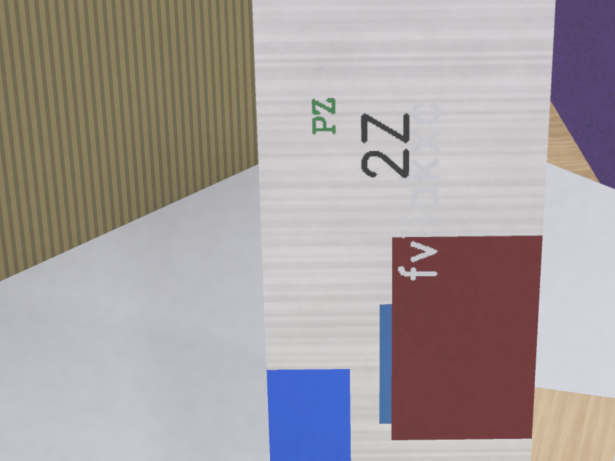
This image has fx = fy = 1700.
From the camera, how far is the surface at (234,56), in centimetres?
Around 134.6 cm.

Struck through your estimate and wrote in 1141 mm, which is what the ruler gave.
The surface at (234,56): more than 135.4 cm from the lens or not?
no

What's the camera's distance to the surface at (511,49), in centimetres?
Depth: 35.6 cm.

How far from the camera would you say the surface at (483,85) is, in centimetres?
The depth is 36 cm.

